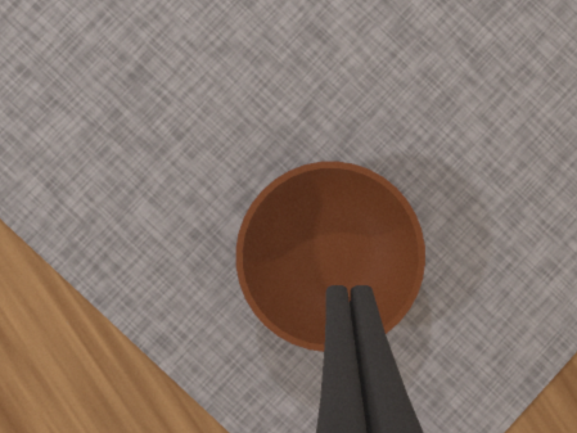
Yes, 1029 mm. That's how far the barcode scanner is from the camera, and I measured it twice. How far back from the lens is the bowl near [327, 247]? Approximately 245 mm
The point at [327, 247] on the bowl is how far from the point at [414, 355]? Approximately 68 mm
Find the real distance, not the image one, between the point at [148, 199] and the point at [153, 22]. Approximately 87 mm
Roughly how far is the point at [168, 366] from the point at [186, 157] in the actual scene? Approximately 101 mm
